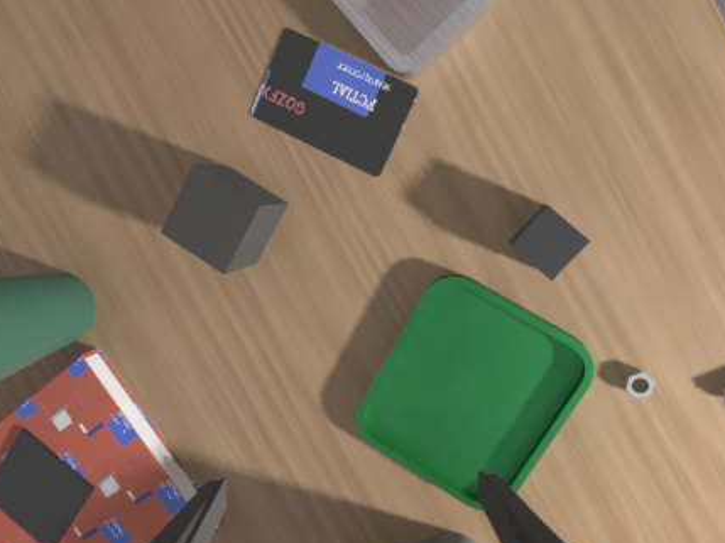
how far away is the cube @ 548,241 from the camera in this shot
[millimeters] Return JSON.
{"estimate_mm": 272}
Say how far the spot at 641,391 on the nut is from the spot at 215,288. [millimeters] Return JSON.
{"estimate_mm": 254}
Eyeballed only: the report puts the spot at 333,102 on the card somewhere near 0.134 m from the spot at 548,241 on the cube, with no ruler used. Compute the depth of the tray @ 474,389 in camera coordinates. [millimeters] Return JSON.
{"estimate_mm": 316}
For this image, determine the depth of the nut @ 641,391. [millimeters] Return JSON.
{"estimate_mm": 294}
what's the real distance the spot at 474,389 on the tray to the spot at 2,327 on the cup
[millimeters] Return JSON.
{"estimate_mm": 258}
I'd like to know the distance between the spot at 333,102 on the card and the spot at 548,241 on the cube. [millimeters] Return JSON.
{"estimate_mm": 141}
